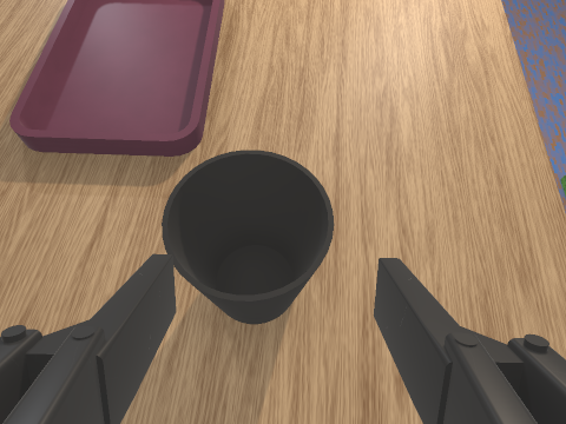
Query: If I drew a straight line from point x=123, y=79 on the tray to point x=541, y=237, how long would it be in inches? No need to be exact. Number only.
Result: 16
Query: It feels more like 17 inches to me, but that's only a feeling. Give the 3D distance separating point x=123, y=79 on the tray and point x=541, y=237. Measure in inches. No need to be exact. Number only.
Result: 16
